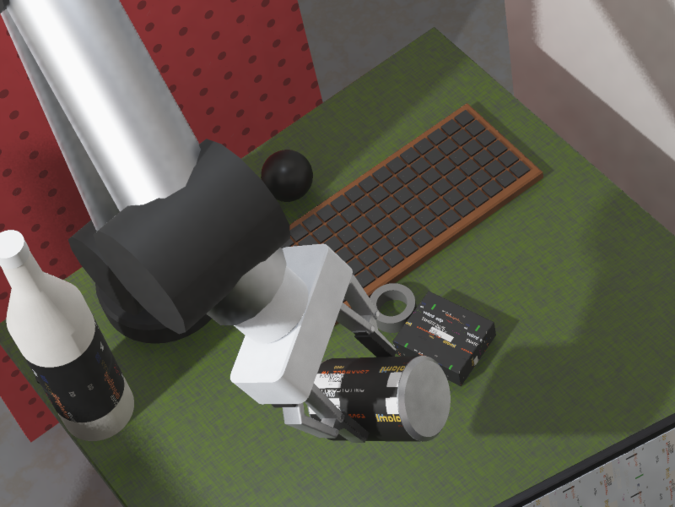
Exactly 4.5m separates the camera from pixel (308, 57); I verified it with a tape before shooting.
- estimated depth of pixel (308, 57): 4.5m
